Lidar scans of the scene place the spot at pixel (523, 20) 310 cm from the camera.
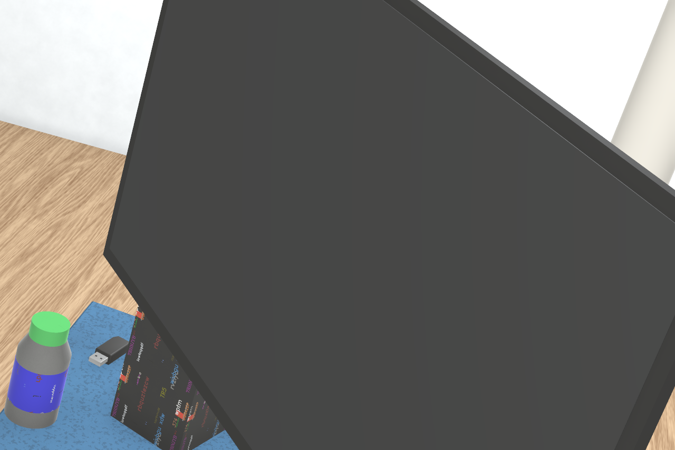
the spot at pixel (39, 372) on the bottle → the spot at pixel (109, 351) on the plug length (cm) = 12.1
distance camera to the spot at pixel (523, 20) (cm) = 310
